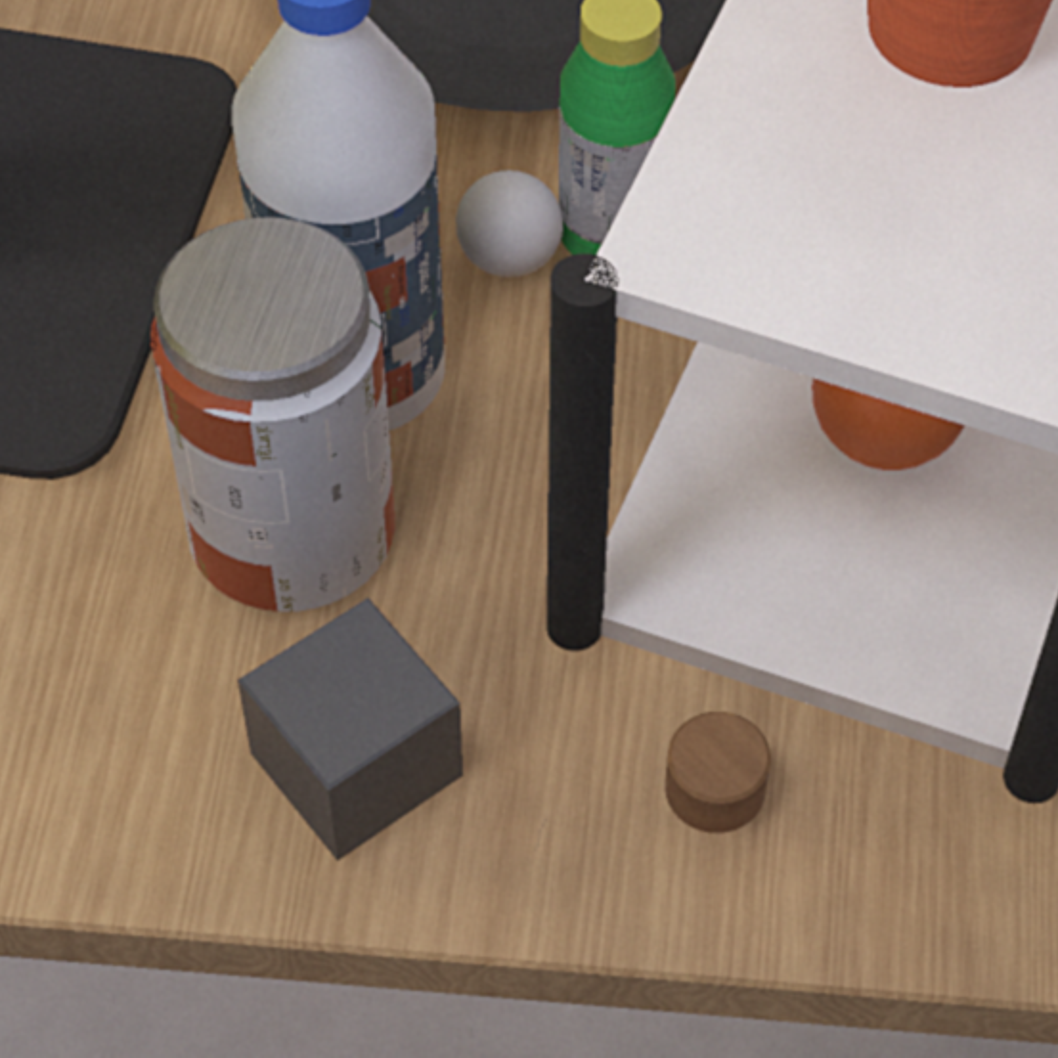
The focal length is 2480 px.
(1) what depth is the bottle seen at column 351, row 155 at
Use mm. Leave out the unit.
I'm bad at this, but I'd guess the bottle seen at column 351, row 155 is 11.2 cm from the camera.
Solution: 836
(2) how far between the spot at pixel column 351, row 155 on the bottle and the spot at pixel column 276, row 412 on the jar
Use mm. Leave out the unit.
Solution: 93
